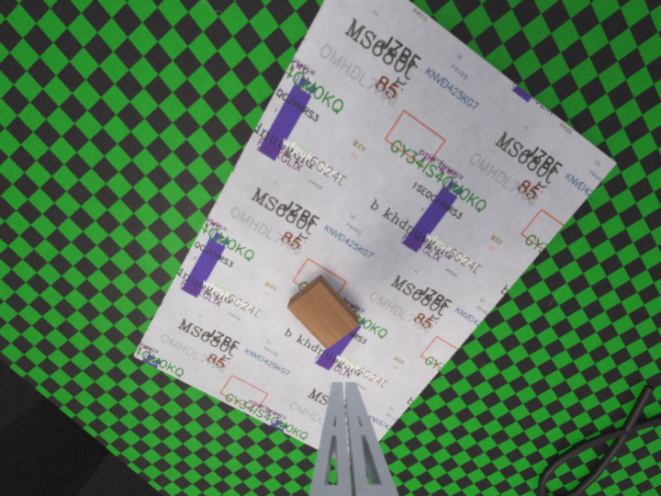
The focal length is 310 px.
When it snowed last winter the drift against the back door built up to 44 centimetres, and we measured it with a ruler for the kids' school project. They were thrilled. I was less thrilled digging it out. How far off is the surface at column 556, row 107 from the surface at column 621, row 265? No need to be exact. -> Approx. 10 centimetres
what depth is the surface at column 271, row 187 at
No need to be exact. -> Approx. 15 centimetres
